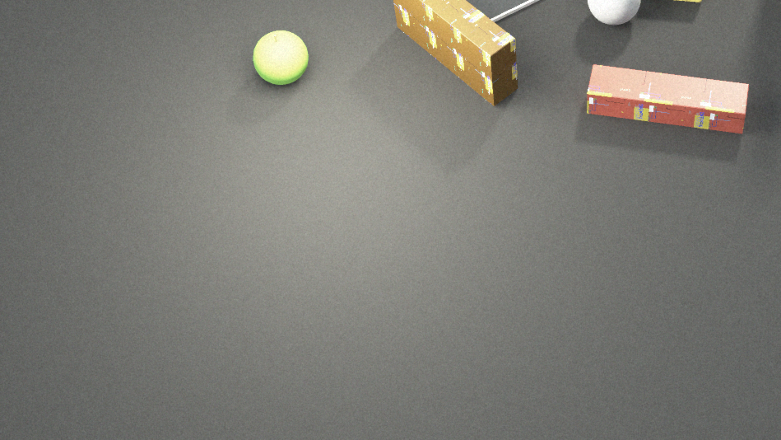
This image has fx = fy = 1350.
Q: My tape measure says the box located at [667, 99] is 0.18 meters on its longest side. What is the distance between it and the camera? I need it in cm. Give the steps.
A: Real size = 18.0 cm (your figure)
Edge pixels: (588, 89), (746, 109)
Size in pixels = √((746 − 588)² + (109 − 89)²) = 159 px
Depth = focal length × real size ÷ size in pixels = 1350 × 18.0 ÷ 159 = 152.8 cm
